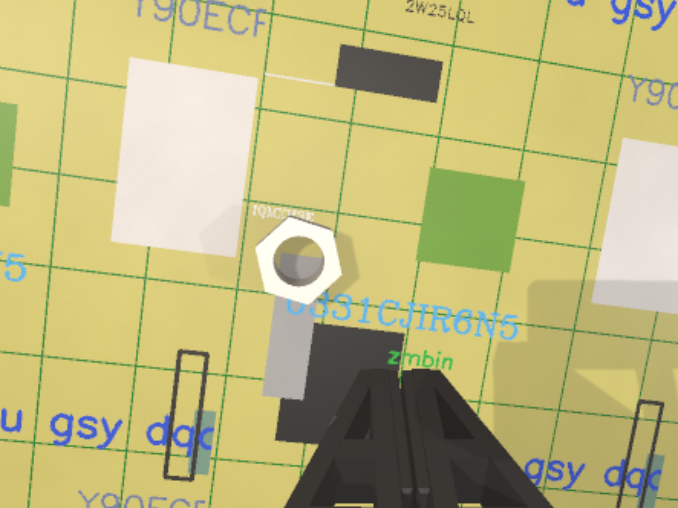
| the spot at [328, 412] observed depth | 9.6 inches. |
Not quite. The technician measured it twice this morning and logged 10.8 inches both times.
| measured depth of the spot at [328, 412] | 10.8 inches. |
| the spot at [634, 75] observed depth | 10.4 inches. |
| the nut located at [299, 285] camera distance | 9.8 inches. |
